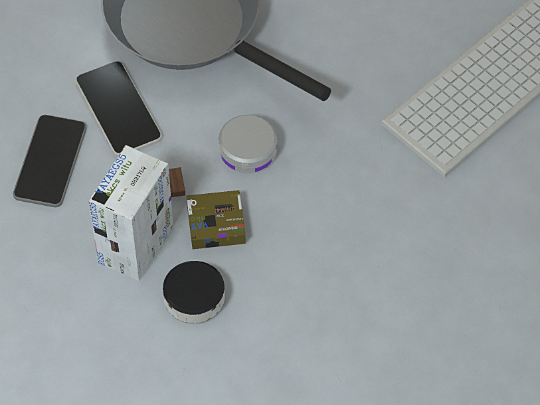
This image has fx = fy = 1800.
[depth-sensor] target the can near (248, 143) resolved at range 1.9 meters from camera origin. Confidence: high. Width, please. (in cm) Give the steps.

Distance = 190.0 cm (given)
Edges: (218, 144), (276, 144)
Apparent span = 276 − 218 = 58 px
Physical span = distance × apparent span ÷ focal length = 190.0 × 58 ÷ 1800 = 6.1 cm
